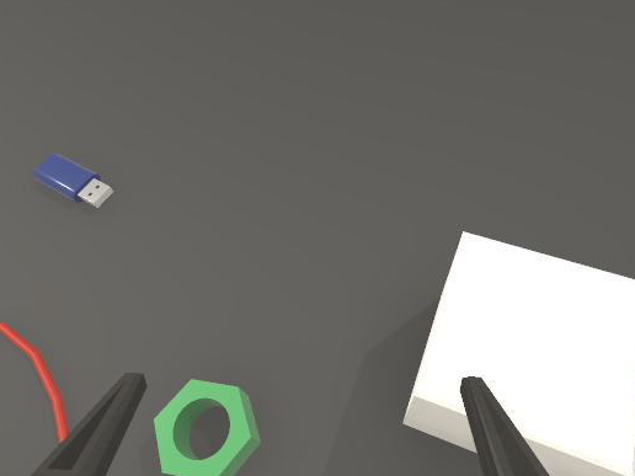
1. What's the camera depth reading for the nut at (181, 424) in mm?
171
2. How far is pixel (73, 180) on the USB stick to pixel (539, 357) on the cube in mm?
229
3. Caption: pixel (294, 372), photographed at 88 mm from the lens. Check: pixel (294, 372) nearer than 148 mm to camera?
Yep
